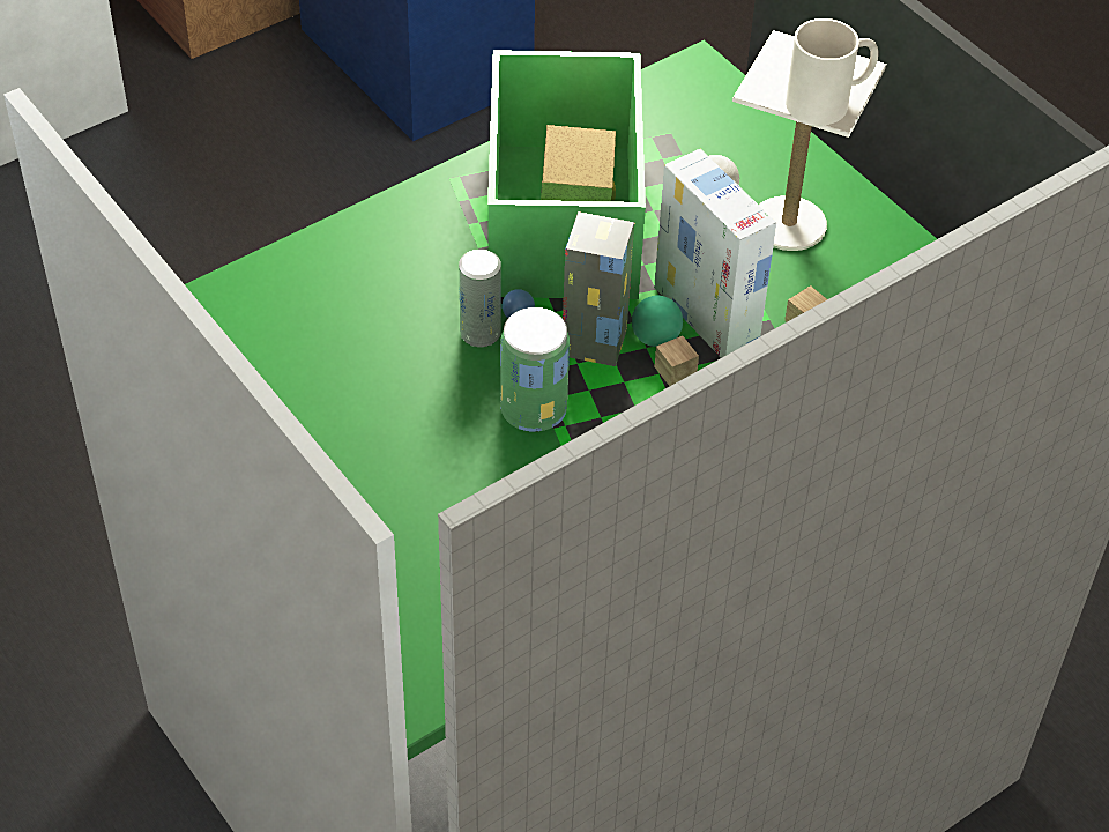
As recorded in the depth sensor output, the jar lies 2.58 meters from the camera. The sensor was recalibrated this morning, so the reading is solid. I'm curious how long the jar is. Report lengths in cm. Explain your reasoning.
Distance = 258.0 cm (from the question)
Endpoints: (534, 307), (534, 431)
Size in the image = 431 - 307 = 124 px
Focal length ≈ 2090 px
Actual size = distance · size in the image / focal length = 258.0 · 124 / 2090 = 15.3 cm
